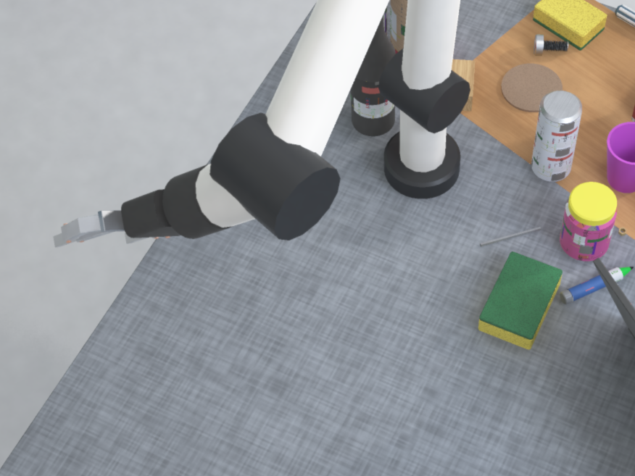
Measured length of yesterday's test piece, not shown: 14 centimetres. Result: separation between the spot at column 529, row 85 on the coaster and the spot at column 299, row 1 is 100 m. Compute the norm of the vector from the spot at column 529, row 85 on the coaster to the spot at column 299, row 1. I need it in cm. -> It looks closer to 104 centimetres, so I'd double-check that 100 m.
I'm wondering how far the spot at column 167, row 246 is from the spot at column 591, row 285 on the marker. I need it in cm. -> Just about 54 centimetres.
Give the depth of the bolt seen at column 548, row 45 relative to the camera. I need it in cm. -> 188 centimetres.
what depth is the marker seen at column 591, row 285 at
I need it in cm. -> I'd say 167 centimetres.
